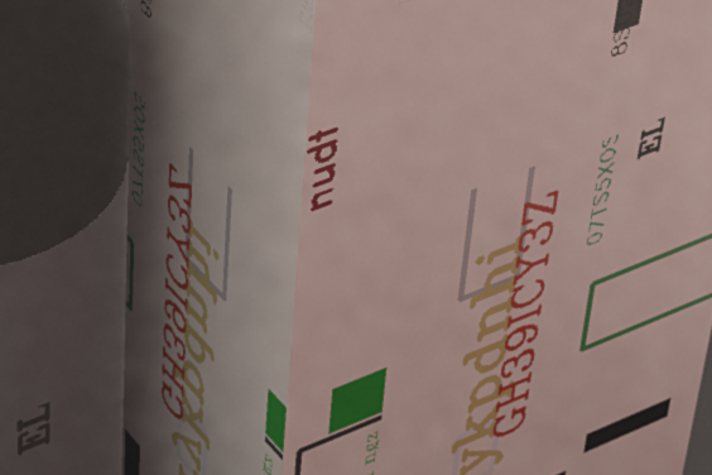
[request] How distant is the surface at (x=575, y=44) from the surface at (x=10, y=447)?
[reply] About 0.108m apart.
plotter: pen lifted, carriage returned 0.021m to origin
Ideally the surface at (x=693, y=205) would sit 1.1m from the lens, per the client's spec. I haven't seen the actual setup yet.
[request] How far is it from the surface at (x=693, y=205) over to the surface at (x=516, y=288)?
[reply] Just about 0.037m.
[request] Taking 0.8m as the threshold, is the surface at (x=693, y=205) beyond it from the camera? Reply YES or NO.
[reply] NO
